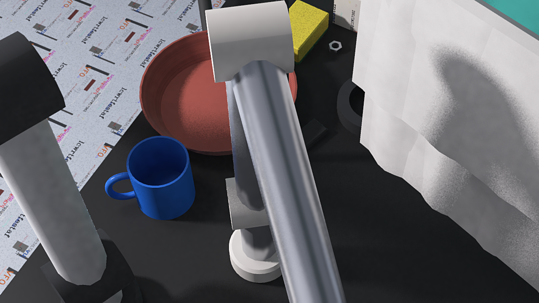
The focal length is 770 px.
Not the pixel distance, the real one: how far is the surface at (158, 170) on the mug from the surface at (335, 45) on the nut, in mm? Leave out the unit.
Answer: 366
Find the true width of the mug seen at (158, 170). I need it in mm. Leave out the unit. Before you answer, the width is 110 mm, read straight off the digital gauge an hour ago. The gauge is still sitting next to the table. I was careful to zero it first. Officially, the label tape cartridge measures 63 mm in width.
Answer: 110
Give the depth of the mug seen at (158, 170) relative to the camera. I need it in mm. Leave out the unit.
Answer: 1143
